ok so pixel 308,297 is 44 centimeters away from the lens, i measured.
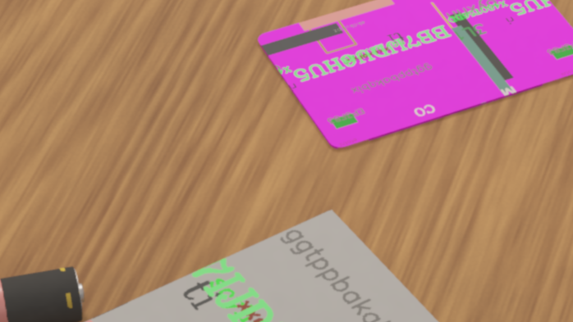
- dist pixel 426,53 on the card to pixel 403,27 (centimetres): 1
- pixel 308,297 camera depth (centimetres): 44
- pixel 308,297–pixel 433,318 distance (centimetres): 2
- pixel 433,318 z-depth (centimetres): 44
